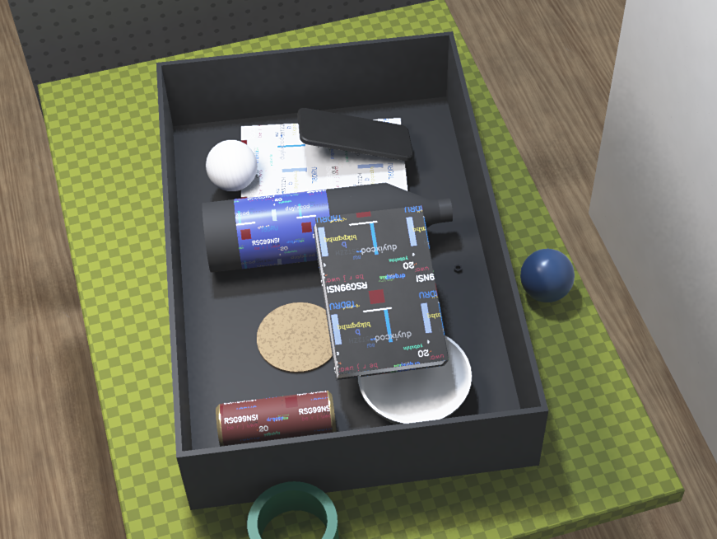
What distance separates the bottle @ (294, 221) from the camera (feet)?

The z-distance from the camera to the bottle @ (294, 221) is 5.4 ft.

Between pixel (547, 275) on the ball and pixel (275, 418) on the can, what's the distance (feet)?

Pixel (547, 275) on the ball and pixel (275, 418) on the can are 1.2 ft apart.

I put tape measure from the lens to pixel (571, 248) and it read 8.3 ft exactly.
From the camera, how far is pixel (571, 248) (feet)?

Pixel (571, 248) sits 8.3 ft from the camera.

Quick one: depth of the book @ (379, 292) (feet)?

Seen from the camera, the book @ (379, 292) lies at a depth of 5.1 ft.

